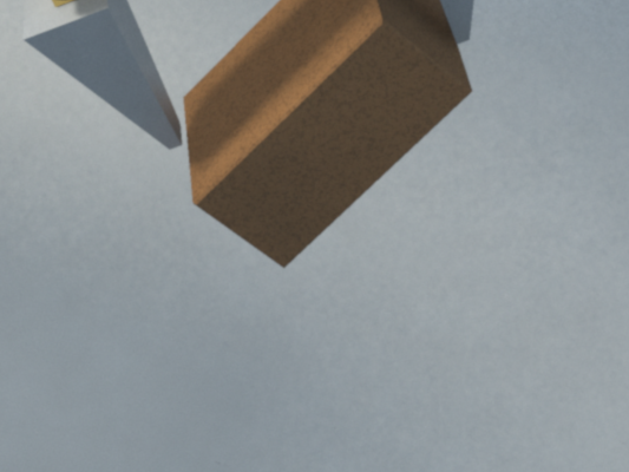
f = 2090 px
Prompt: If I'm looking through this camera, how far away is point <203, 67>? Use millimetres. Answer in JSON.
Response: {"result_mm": 818}

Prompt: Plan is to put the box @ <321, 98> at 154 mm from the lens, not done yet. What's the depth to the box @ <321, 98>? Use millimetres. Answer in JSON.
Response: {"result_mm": 575}

